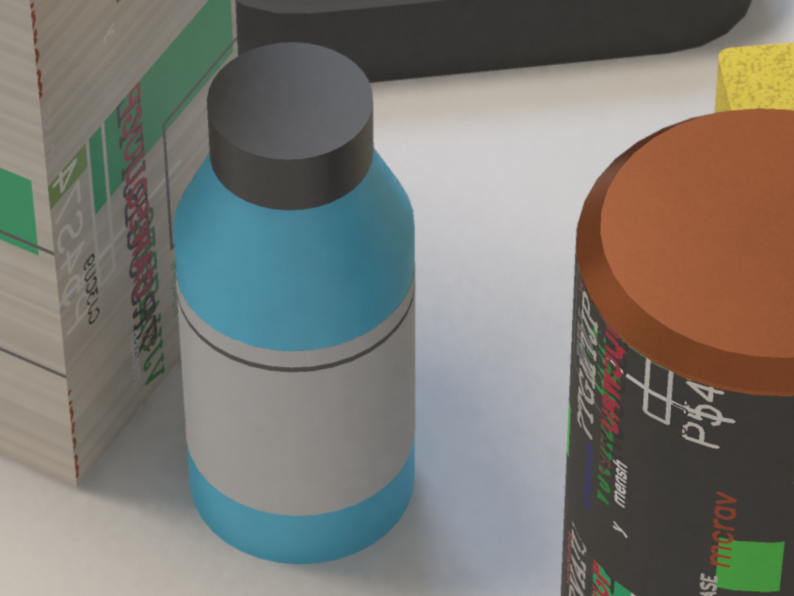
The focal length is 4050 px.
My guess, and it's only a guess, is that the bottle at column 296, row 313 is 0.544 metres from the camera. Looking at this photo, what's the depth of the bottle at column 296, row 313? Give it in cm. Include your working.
Real size ≈ 4.4 cm
Opposite edges: (178, 303), (414, 303)
Apparent size = 414 - 178 = 236 px
Depth = focal length · real size / apparent size = 4050 · 4.4 / 236 = 75.5 cm
